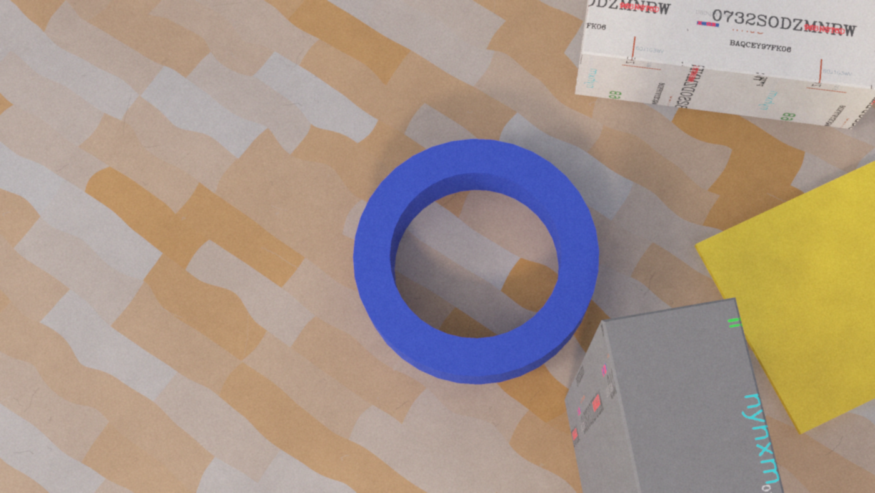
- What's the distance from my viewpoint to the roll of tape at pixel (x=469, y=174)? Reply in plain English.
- Relative to the camera, the roll of tape at pixel (x=469, y=174) sits at a depth of 18.8 in.
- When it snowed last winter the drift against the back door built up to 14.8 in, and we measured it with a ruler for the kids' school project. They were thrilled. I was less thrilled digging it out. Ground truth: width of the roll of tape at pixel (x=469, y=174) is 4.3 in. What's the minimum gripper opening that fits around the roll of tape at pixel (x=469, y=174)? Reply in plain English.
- The roll of tape at pixel (x=469, y=174) has a width of 4.3 in.
